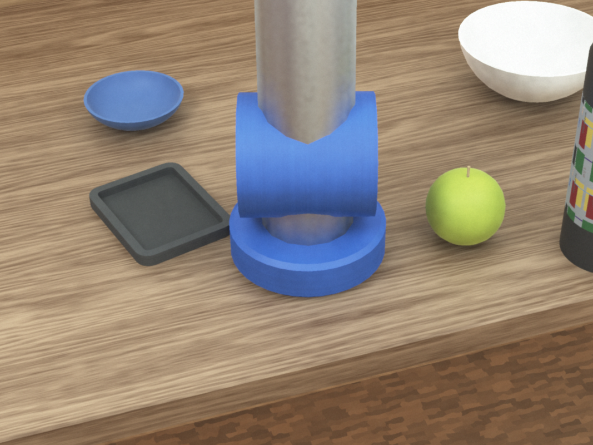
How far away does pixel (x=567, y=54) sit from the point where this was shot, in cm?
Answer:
~123.2 centimeters.
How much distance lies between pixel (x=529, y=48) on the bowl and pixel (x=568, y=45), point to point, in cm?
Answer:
~4.1 centimeters.
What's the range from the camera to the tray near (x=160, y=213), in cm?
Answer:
~104.7 centimeters.
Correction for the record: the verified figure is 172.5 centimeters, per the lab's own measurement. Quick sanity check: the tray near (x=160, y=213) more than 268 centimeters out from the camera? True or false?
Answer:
False.
